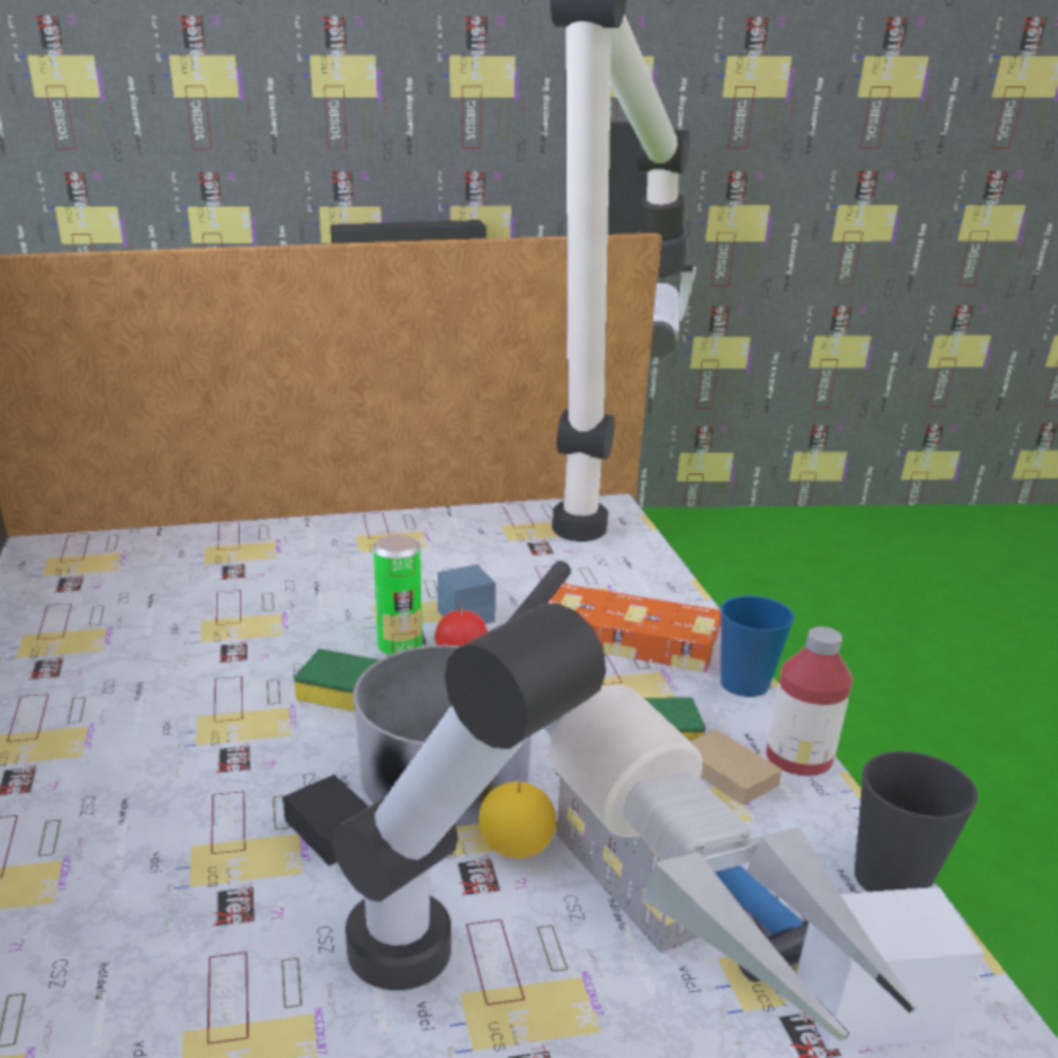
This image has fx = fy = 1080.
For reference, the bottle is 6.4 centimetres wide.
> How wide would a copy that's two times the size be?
12.8 centimetres
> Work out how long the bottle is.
15 centimetres
